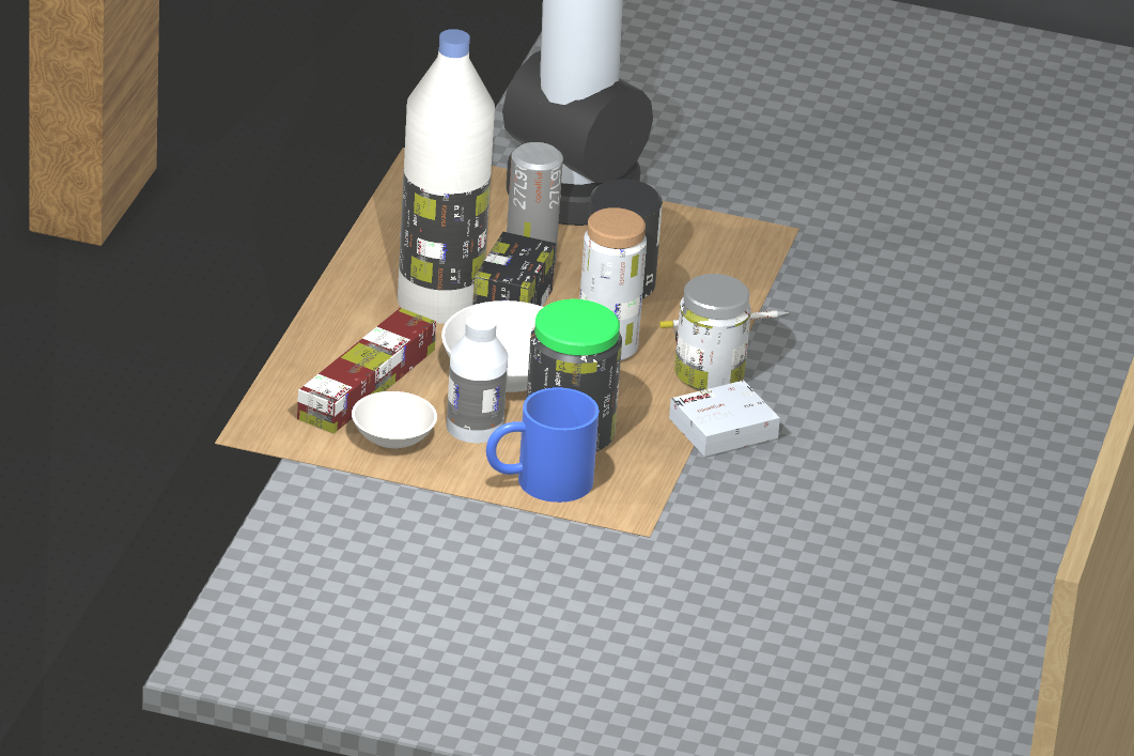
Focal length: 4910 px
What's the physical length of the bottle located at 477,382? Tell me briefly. It's about 0.13 m long.
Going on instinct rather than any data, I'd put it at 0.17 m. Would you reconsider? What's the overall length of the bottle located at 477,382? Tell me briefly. I'd say 0.13 m.
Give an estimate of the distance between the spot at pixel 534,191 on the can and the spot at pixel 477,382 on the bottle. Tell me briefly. I get 0.32 m.
